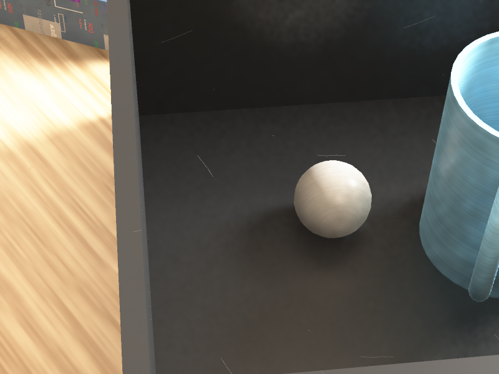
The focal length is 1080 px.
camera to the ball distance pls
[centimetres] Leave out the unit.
53.5
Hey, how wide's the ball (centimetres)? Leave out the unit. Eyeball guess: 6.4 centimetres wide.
3.9
